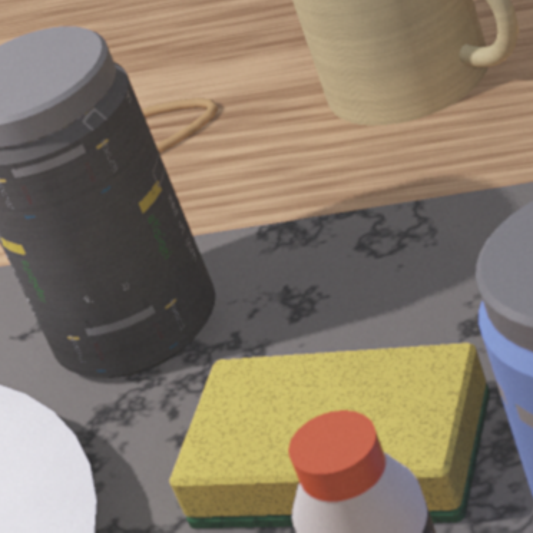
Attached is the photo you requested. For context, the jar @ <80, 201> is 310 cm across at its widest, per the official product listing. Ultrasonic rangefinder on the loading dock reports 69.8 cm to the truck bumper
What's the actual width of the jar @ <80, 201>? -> 310 cm can't be right. It looks like about 8 cm.
